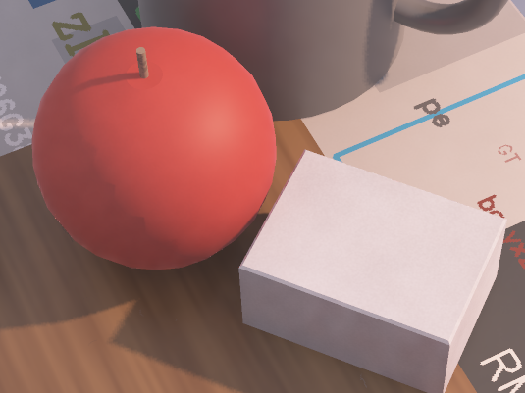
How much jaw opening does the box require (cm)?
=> 6.8
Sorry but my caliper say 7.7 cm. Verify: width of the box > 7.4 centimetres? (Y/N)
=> Y
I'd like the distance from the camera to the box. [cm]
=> 48
